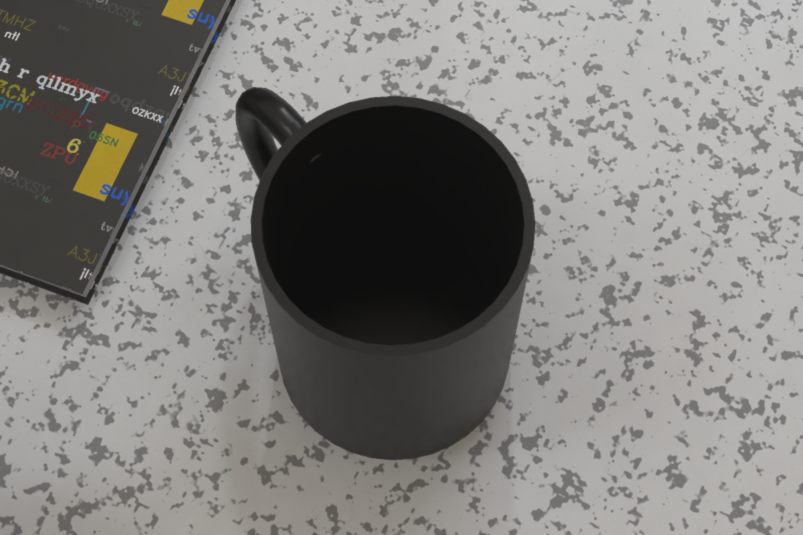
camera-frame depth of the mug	51 cm.
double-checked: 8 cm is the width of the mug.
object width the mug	8 cm.
